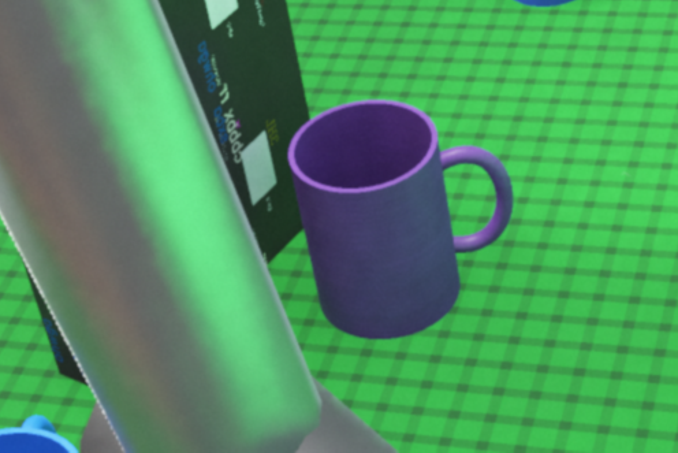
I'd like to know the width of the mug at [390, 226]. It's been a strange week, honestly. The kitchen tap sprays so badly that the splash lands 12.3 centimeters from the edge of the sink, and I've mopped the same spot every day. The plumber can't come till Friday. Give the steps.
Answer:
Depth ≈ 107.4 cm
Edges: (305, 235), (512, 190)
Size in the image = √((512 − 305)² + (235 − 190)²) = 212 px
Focal length ≈ 1940 px
Physical size = depth × size in the image / focal length = 107.4 × 212 / 1940 = 11.7 cm
